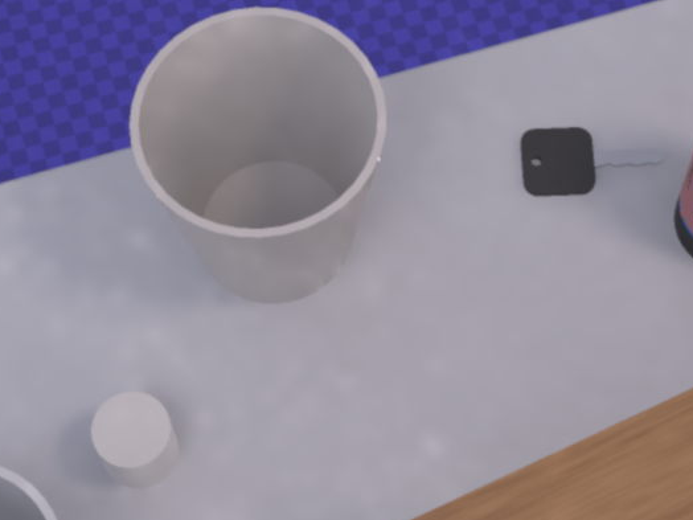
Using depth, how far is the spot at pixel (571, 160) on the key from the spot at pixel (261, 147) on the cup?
about 120 millimetres
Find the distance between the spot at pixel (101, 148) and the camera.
about 1421 millimetres
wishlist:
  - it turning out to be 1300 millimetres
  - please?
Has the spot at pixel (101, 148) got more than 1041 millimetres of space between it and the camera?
yes
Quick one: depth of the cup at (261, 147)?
about 706 millimetres
